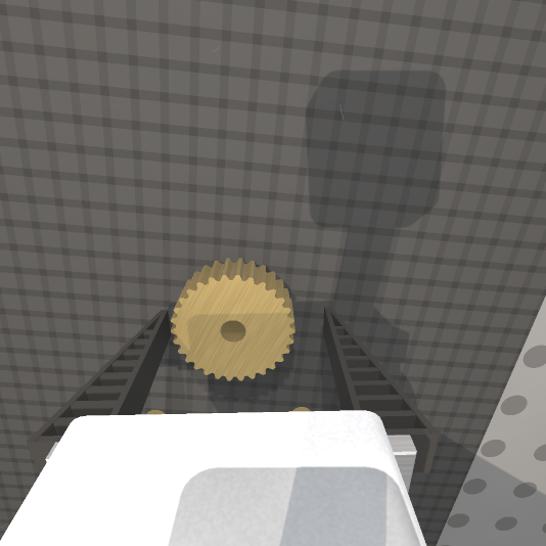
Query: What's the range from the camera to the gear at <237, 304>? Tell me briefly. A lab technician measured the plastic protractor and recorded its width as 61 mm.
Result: 153 mm.
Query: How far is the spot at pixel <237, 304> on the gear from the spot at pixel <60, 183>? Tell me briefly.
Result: 85 mm or so.
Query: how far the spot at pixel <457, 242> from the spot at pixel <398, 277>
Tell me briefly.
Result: Straight line: 28 mm.
